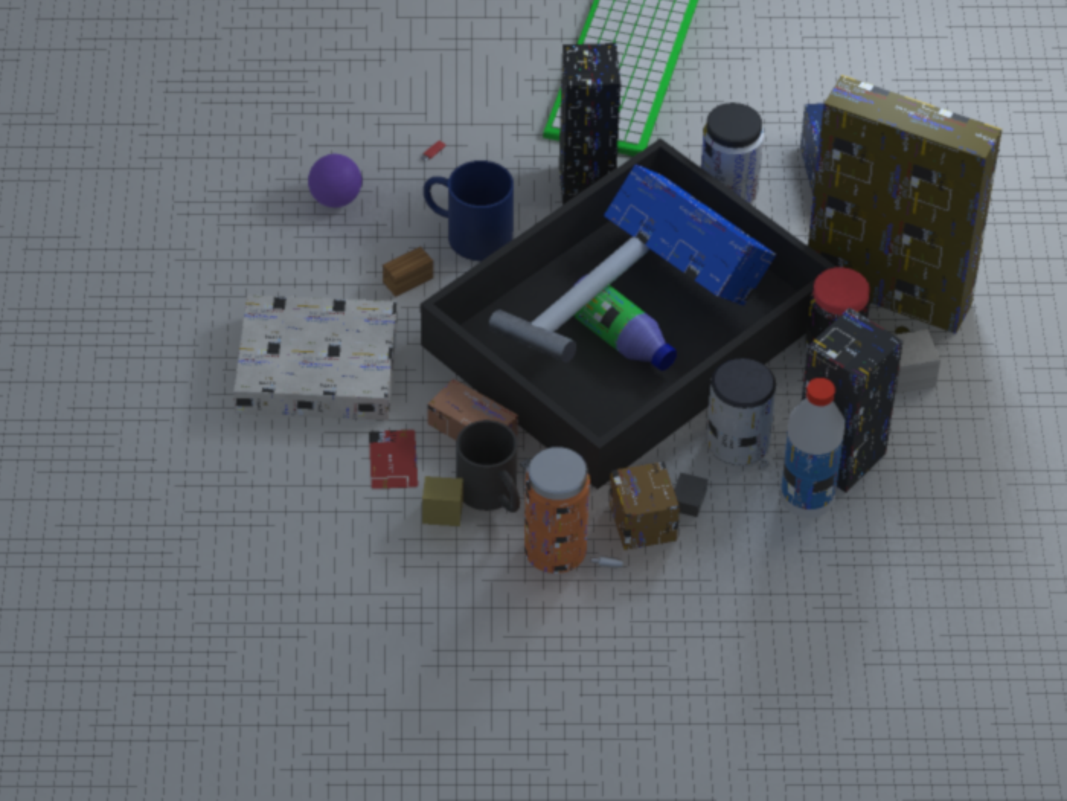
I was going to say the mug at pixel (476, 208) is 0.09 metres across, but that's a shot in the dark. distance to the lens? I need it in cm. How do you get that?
Real size ≈ 9.4 cm
Opposite edges: (448, 223), (513, 186)
Apparent size = √((513 - 448)² + (223 - 186)²) = 75 px
Focal length ≈ 3280 px
Distance = focal length · real size / apparent size = 3280 · 9.4 / 75 = 411.1 cm
